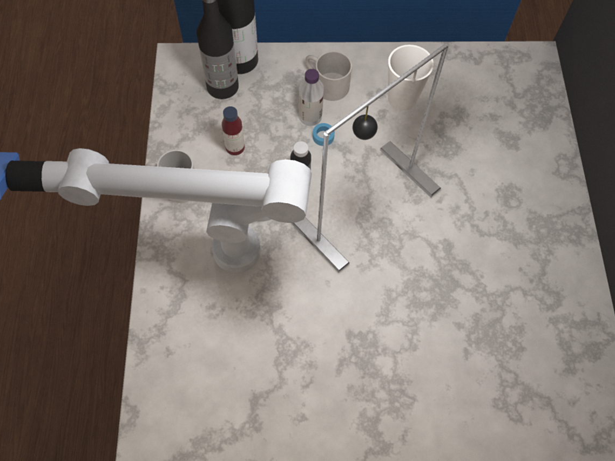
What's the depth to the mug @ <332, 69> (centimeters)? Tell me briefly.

163 centimetres or so.

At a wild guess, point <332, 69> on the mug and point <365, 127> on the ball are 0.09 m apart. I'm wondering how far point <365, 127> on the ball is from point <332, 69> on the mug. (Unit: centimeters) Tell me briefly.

The distance is about 52.5 centimetres.

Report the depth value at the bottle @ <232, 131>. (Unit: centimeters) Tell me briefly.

About 145.7 centimetres from the camera.

